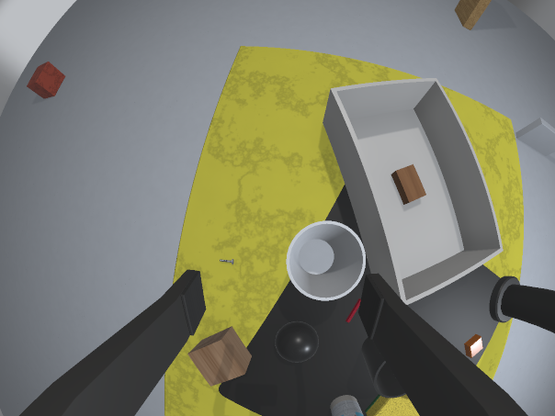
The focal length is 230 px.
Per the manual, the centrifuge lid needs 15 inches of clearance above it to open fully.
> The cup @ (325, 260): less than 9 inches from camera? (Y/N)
N
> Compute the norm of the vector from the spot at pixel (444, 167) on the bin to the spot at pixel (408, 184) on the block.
3.4 inches
